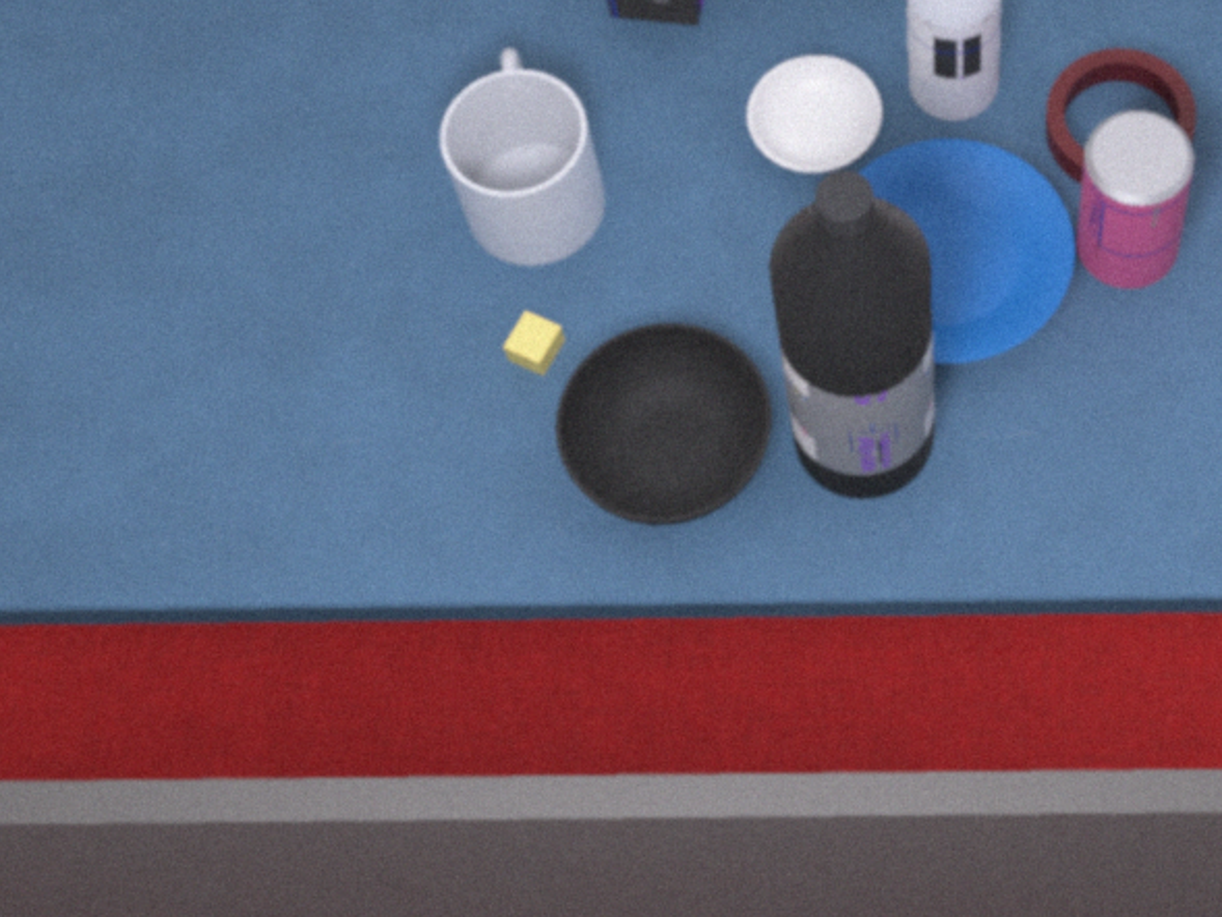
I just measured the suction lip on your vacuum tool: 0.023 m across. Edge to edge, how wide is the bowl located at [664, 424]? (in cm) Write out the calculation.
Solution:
Distance ≈ 151.5 cm
Opposite edges: (557, 424), (770, 424)
Span in pixels = 770 − 557 = 213 px
Focal length ≈ 2470 px
Real span = distance × span in pixels / focal length = 151.5 × 213 / 2470 = 13.1 cm
